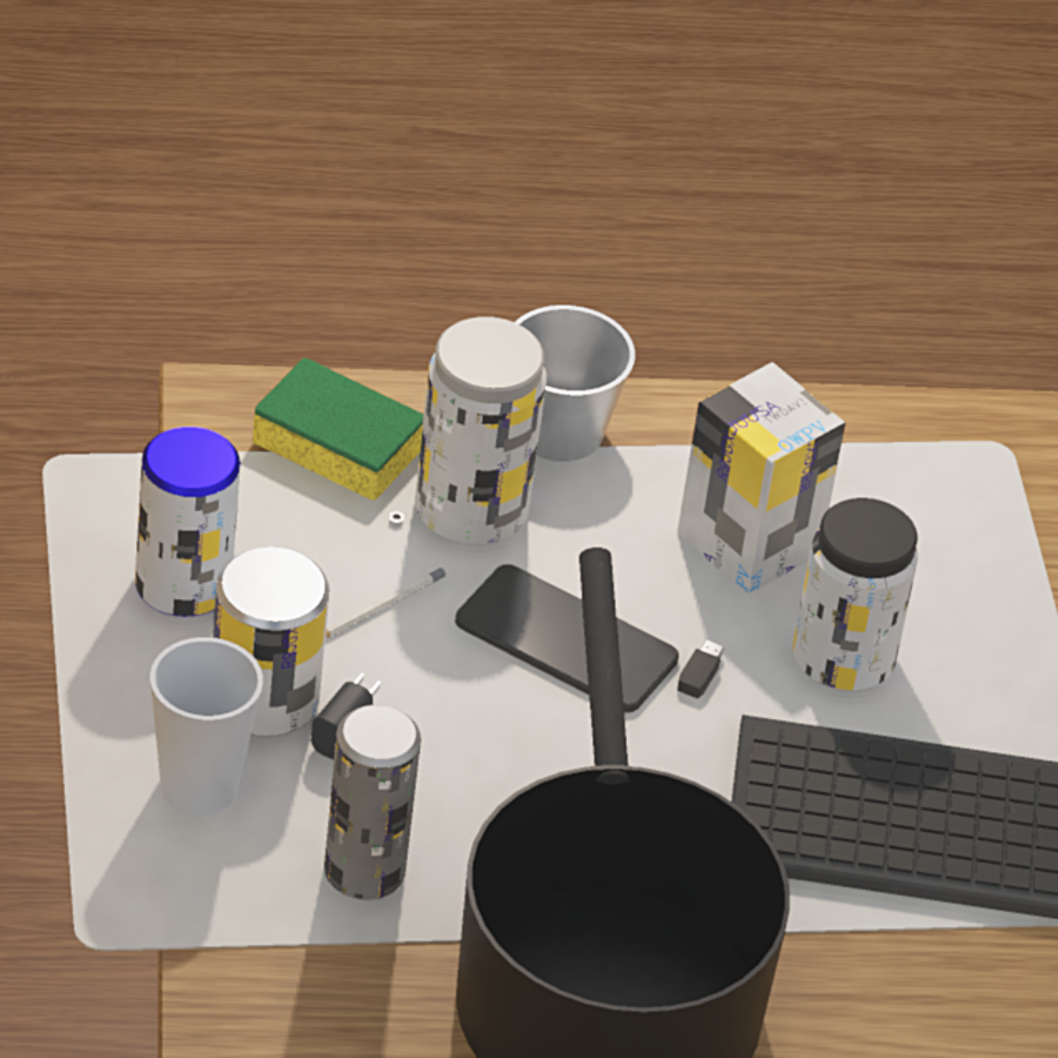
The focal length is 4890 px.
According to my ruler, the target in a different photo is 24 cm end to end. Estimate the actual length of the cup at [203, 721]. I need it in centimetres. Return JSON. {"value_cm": 12}
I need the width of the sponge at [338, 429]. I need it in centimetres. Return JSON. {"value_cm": 7}
